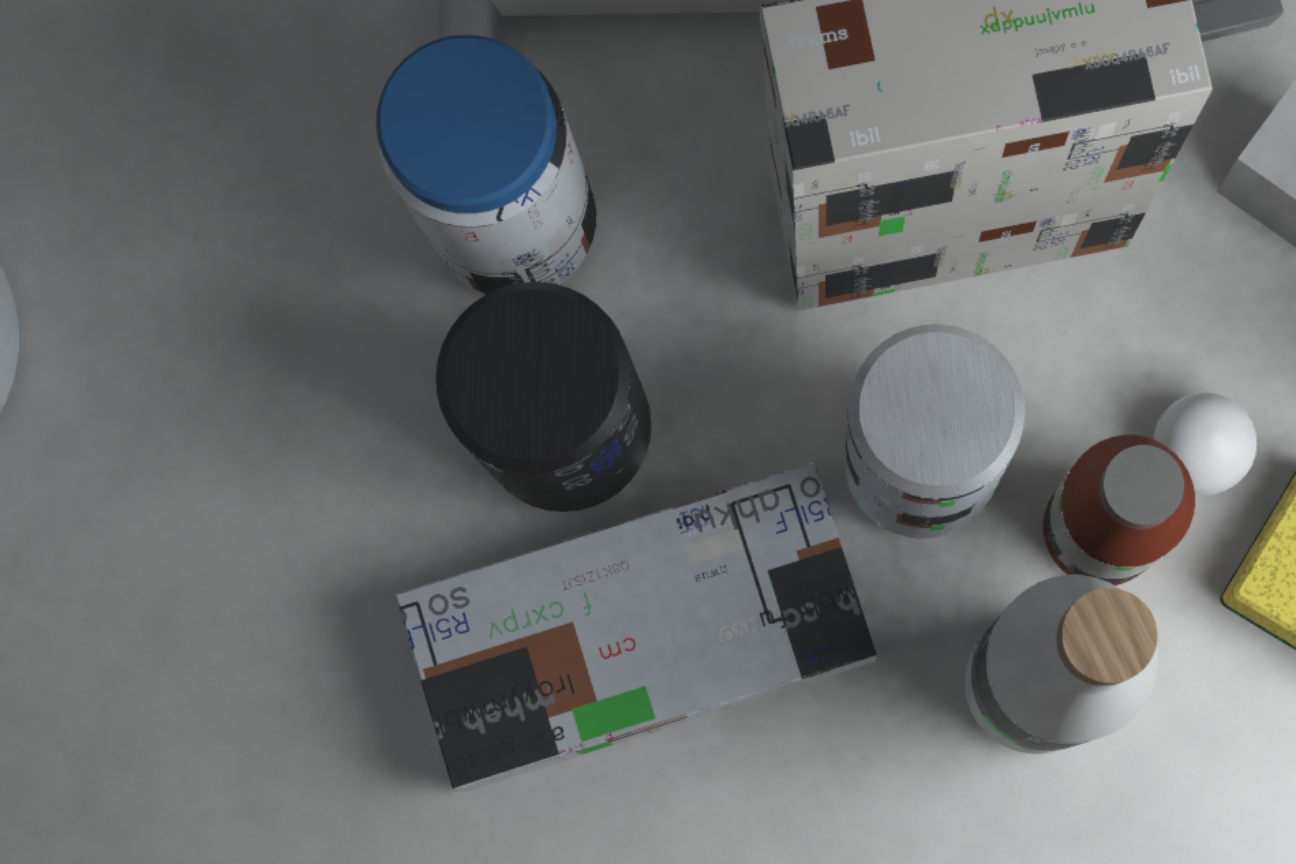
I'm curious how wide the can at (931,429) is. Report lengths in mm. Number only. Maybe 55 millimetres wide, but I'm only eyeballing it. 65
